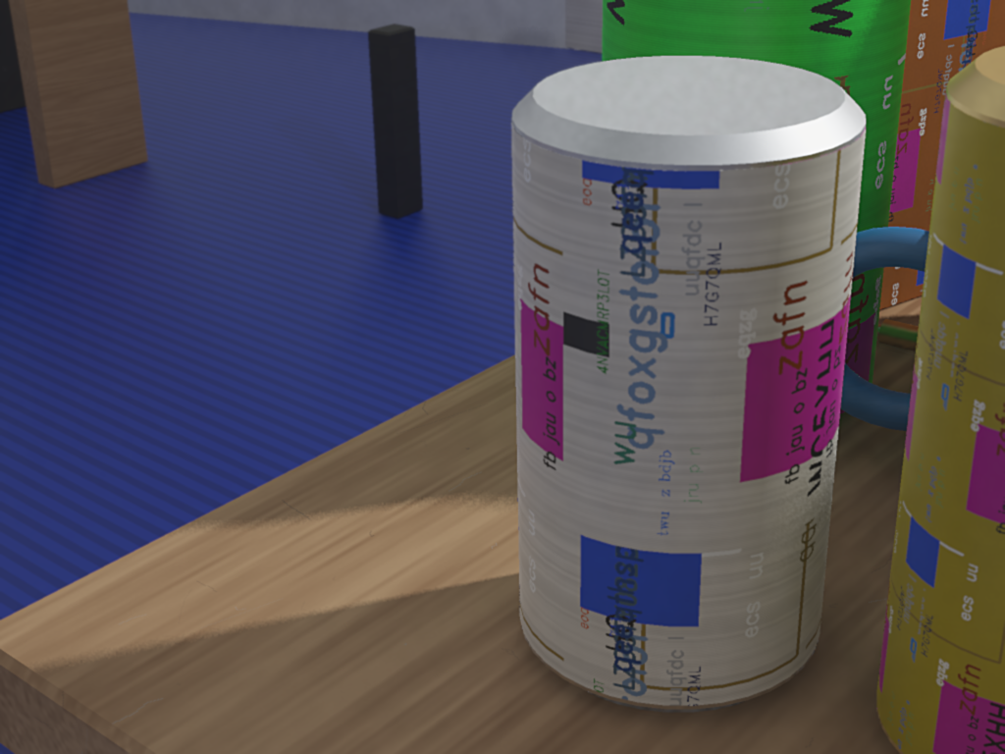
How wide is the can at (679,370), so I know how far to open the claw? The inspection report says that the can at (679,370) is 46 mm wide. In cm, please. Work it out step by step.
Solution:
Actual size = 4.6 cm (your figure)
No estimate is needed, so the answer is 4.6 cm.
